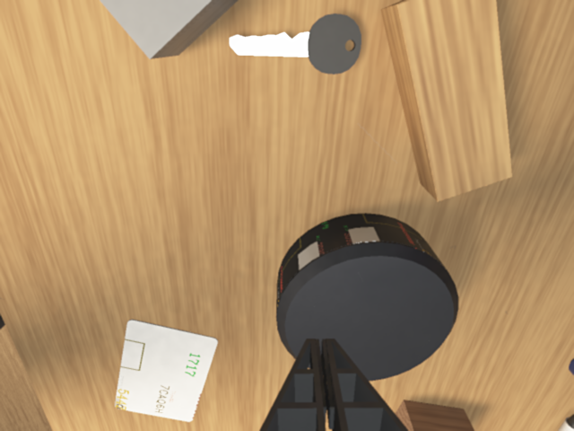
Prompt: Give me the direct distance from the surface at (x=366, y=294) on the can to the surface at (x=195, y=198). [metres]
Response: Approximately 0.091 m.

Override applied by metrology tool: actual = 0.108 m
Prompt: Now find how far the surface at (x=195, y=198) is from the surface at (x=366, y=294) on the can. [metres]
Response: 0.108 m.

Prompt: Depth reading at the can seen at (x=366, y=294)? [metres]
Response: Approximately 0.175 m.

